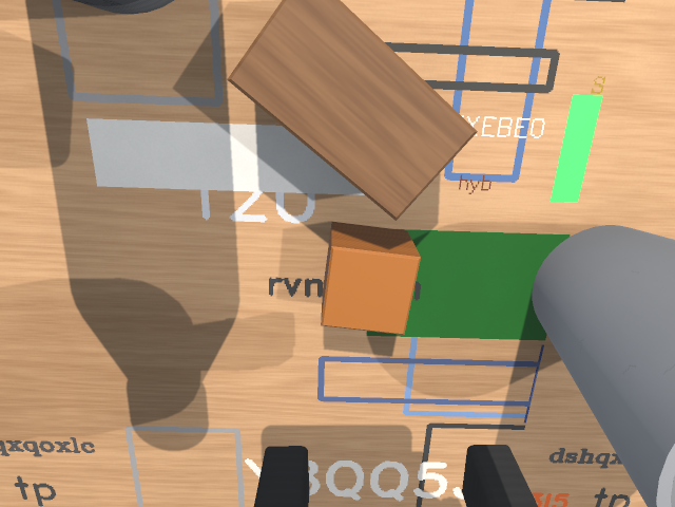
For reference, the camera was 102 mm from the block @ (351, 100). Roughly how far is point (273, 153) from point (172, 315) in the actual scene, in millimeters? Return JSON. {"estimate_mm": 71}
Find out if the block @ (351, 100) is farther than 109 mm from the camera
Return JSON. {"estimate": false}
